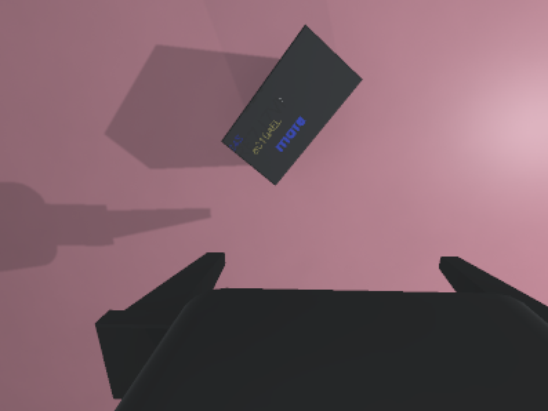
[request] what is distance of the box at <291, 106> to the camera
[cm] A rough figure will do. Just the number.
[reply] 14
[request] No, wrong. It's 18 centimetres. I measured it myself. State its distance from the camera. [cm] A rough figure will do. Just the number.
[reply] 18
